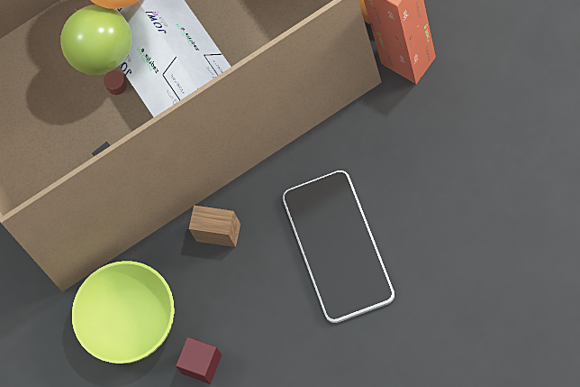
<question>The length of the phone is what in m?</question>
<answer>It's about 0.15 m long.</answer>
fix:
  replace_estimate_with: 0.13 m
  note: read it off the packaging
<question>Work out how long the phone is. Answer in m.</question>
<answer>That's given as 0.13 m.</answer>
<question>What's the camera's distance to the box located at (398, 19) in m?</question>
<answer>1.6 m.</answer>
